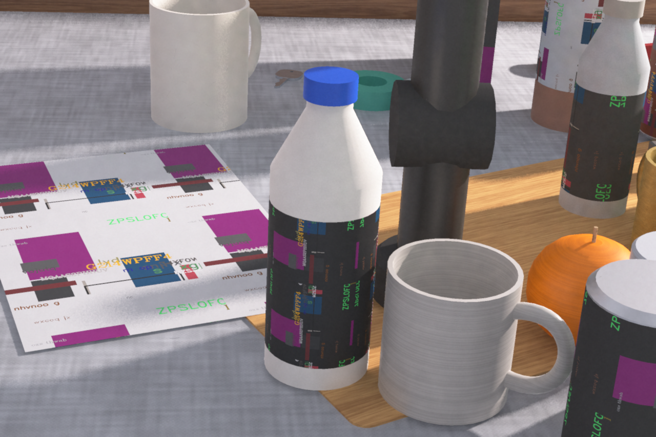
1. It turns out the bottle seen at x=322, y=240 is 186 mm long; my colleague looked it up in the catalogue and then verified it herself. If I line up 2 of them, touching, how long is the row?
372 mm
